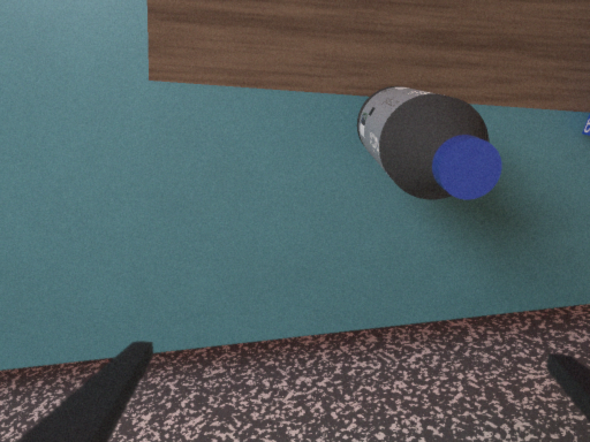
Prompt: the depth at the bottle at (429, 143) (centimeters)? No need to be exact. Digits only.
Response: 26

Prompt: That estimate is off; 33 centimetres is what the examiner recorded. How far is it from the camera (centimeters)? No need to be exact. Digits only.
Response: 33

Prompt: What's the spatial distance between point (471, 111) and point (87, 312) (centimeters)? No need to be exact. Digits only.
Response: 51

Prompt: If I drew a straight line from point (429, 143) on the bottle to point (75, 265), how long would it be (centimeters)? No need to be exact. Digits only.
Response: 46

